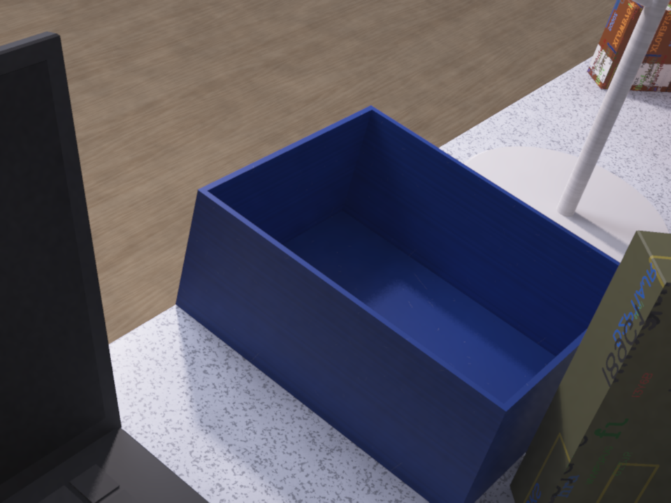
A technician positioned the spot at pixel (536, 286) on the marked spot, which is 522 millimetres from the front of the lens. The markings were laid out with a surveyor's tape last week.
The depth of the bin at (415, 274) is 553 millimetres.
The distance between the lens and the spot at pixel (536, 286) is 522 millimetres.
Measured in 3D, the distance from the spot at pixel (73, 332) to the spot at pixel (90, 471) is 51 millimetres.
